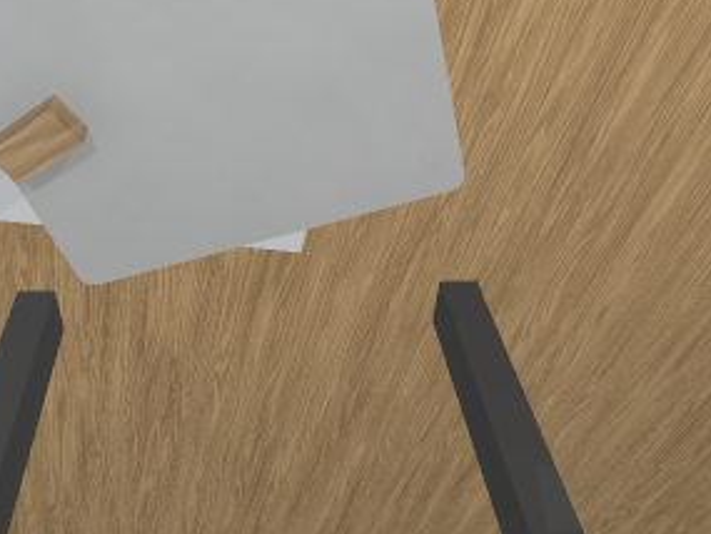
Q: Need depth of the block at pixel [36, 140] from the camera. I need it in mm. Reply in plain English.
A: It's about 433 millimetres away.
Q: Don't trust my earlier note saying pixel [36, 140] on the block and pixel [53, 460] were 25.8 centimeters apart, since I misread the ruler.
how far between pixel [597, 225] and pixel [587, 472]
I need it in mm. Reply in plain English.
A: ~1090 millimetres
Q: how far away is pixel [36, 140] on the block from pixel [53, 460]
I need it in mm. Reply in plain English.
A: Somewhere around 1893 millimetres.
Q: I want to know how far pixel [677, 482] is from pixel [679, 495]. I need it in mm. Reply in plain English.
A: Around 89 millimetres, point to point.
